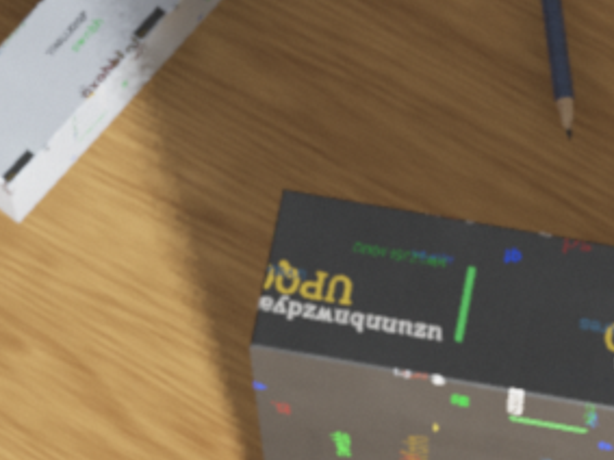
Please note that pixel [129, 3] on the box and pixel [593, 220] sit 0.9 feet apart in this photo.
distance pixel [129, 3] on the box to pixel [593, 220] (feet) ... 0.9
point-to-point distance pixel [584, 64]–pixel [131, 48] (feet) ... 0.8
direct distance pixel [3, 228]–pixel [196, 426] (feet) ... 0.5
